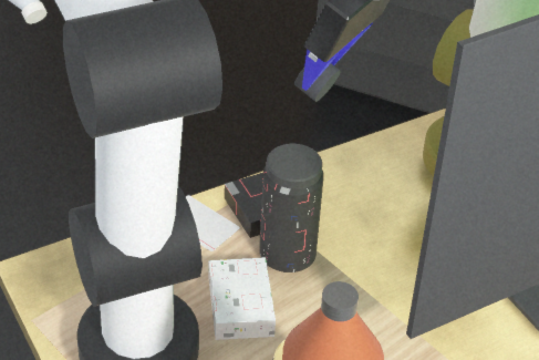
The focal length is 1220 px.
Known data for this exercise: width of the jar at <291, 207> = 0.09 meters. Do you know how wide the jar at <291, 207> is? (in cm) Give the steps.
Real size ≈ 9.0 cm, as given
No estimate is needed, so the answer is 9.0 cm.
